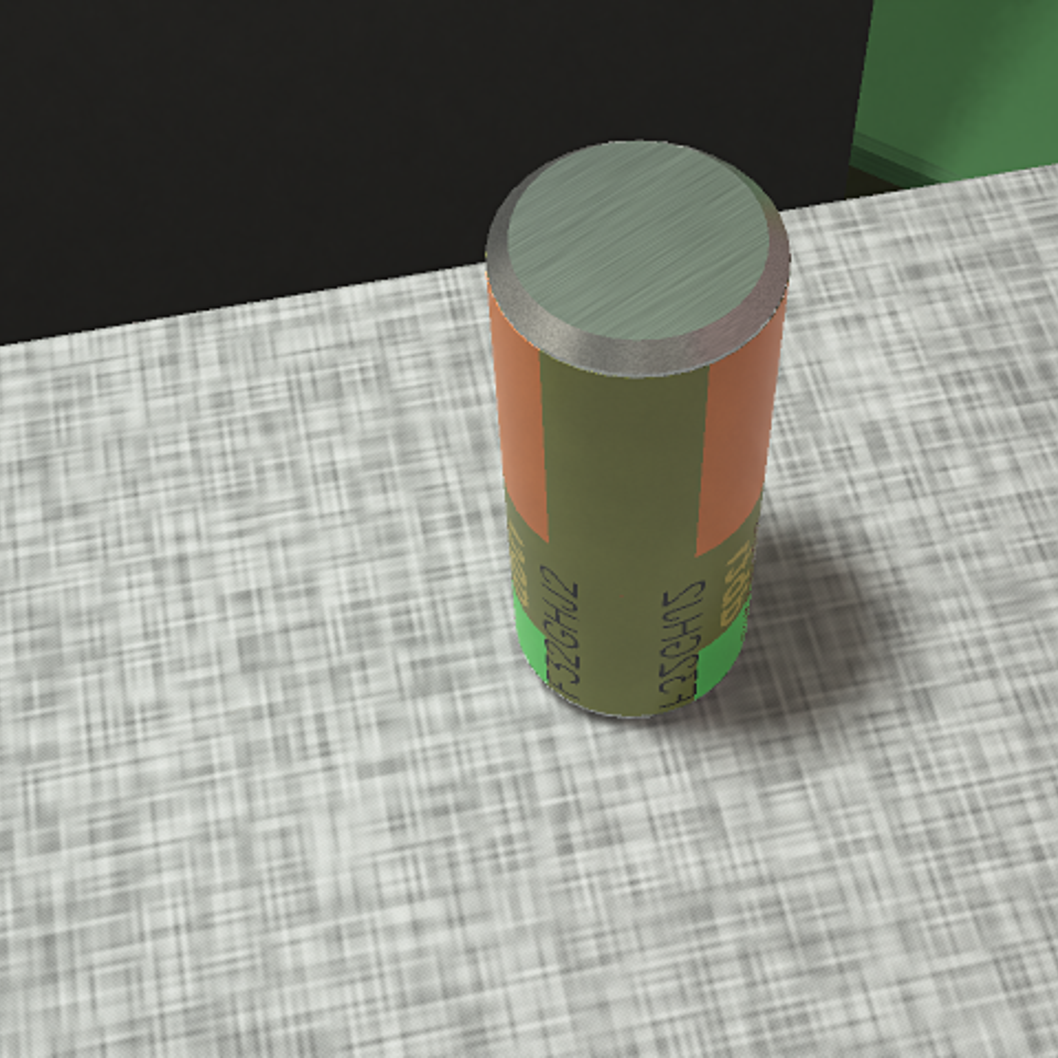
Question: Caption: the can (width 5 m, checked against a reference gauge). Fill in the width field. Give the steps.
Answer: 5 m can't be right, so I'll go by the picture.
Depth: about 35.2 cm
Edge pixels: (499, 429), (770, 429)
Apparent span = 770 - 499 = 271 px
Focal length: about 1900 px
Actual span = depth * apparent span / focal length = 35.2 * 271 / 1900 = 5.0 cm
